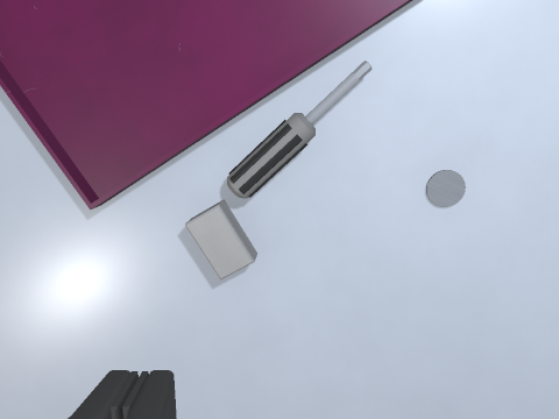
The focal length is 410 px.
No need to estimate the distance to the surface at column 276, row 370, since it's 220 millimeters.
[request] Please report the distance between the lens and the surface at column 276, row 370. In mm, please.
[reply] 220 millimeters
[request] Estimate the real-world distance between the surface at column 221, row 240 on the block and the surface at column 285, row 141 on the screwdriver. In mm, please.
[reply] roughly 55 millimeters
